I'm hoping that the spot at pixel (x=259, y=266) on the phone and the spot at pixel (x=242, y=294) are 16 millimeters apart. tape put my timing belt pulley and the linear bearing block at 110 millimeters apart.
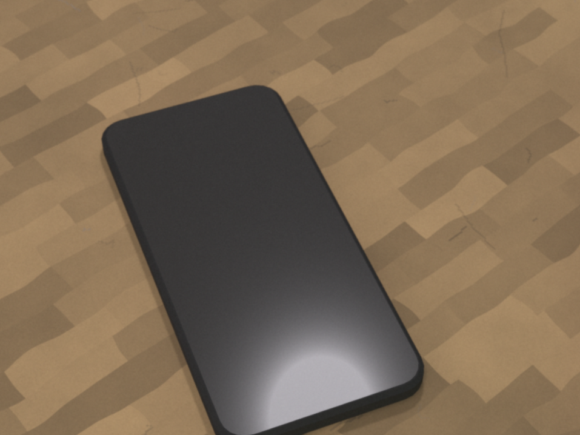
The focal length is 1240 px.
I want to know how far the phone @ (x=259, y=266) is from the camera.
423 millimeters
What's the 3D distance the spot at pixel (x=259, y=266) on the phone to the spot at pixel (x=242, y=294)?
13 millimeters
